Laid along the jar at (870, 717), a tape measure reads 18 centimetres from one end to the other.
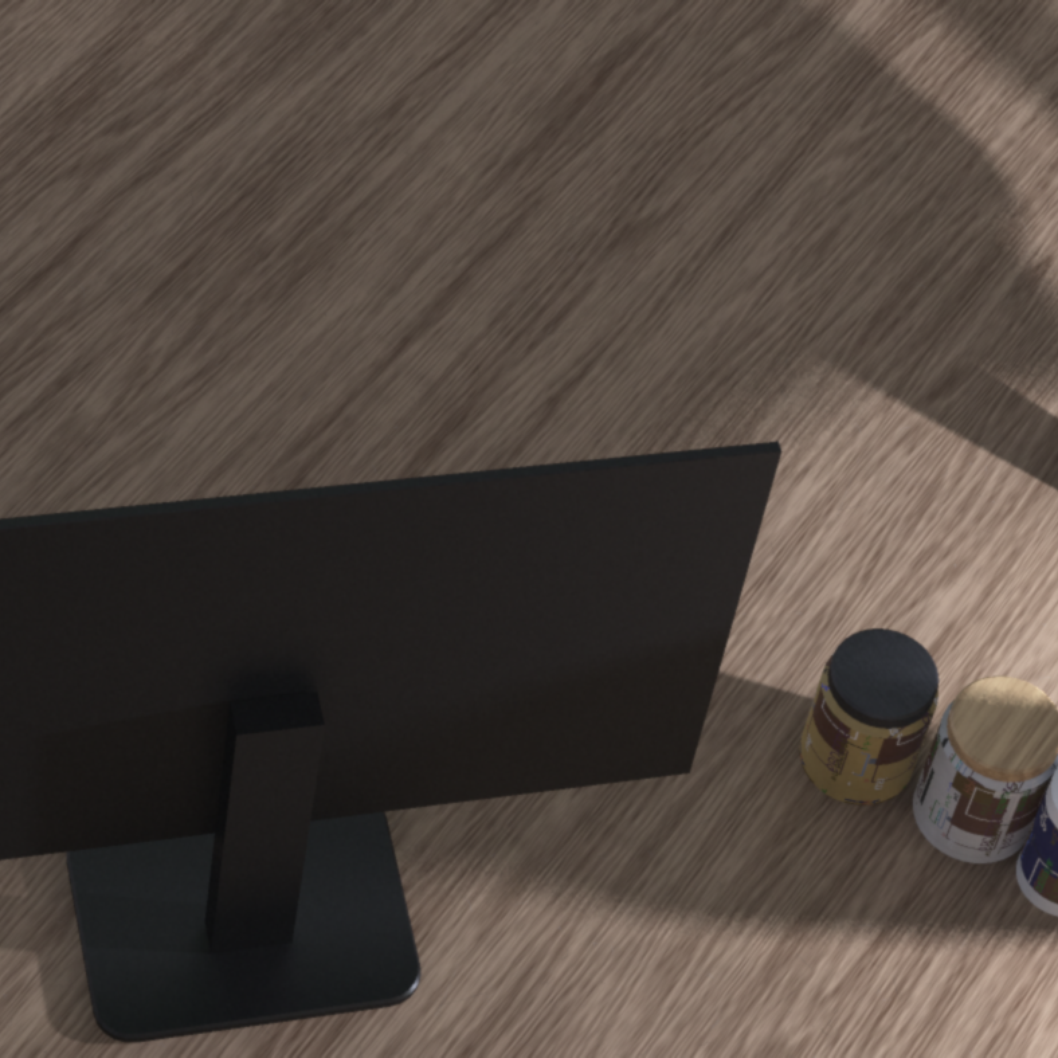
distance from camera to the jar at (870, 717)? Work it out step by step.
Actual size ≈ 18.0 cm (as stated)
Endpoints: (842, 800), (898, 633)
Size in pixels = √((898 - 842)² + (800 - 633)²) = 176 px
Focal length ≈ 3990 px
Depth = focal length · actual size / size in pixels = 3990 · 18.0 / 176 = 408.1 cm
